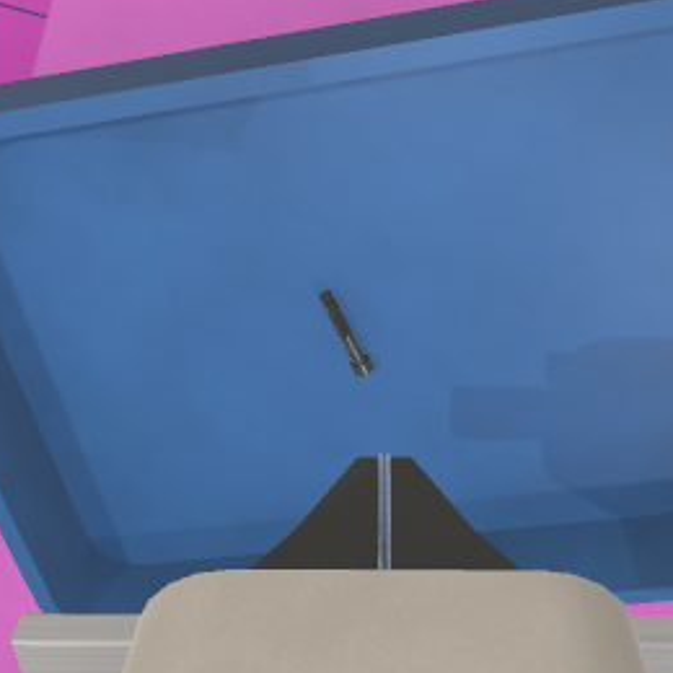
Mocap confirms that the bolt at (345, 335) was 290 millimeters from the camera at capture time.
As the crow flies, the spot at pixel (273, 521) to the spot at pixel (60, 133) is 159 millimeters.
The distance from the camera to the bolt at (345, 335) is 290 millimeters.
